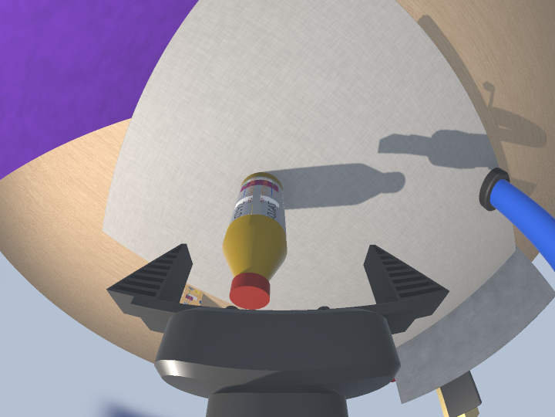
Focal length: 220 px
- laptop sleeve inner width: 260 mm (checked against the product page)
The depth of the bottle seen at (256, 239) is 175 mm.
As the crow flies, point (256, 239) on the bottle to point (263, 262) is 20 mm.
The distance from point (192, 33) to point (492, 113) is 1800 mm.
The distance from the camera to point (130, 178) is 286 mm.
